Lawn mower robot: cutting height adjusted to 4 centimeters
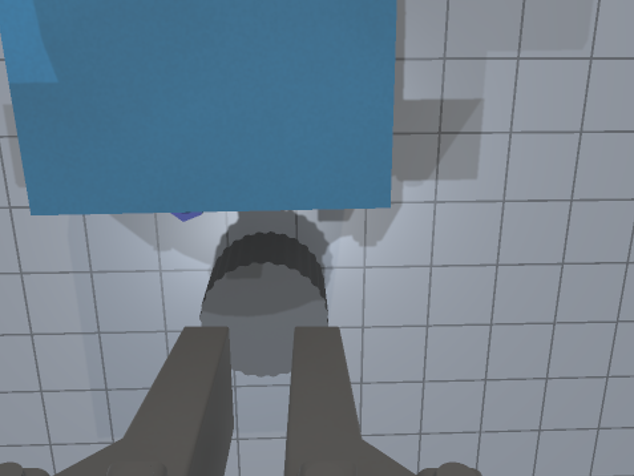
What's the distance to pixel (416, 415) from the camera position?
19.4 centimeters
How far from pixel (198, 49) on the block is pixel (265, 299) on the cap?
7.5 centimeters
